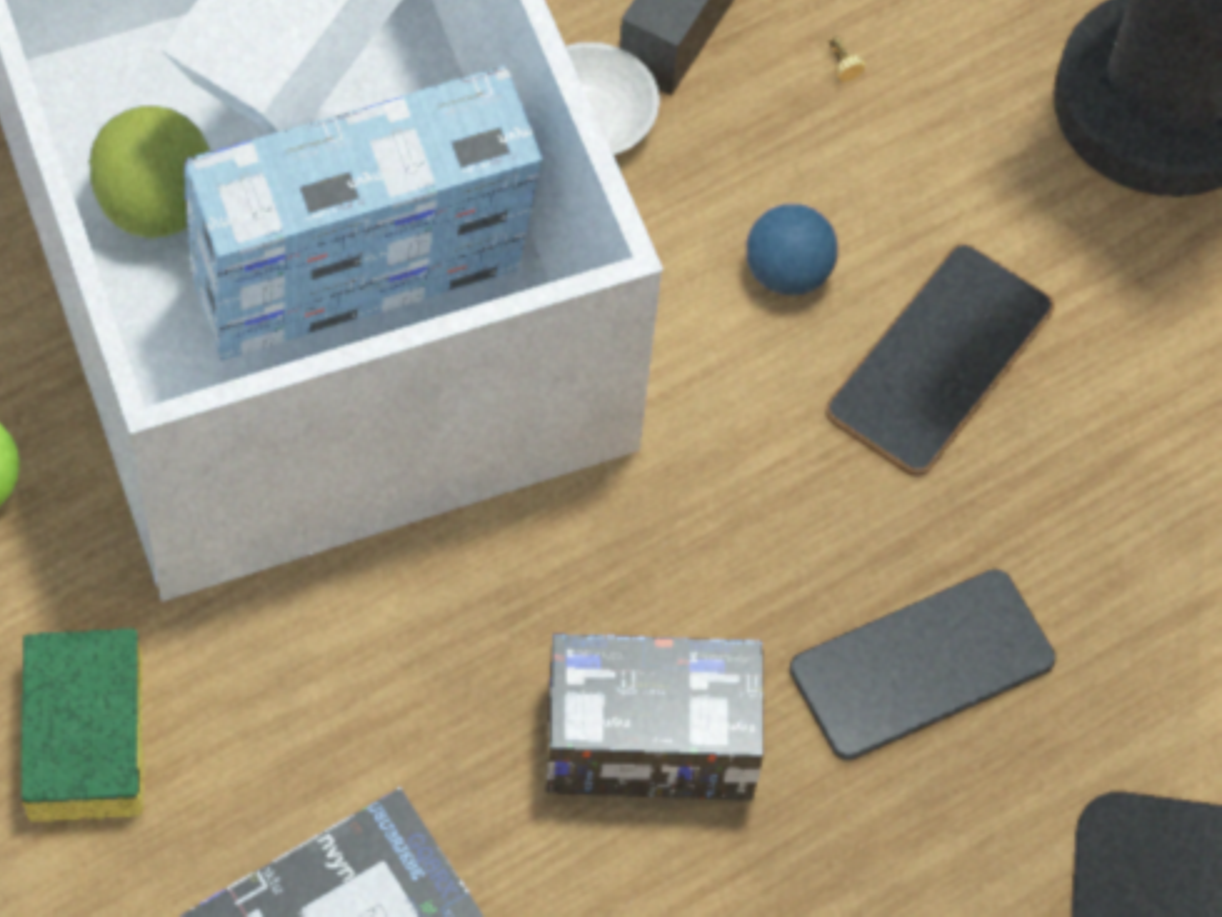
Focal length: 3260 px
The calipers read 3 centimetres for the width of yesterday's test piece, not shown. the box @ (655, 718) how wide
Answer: 12 centimetres
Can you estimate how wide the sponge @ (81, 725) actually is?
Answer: 7 centimetres
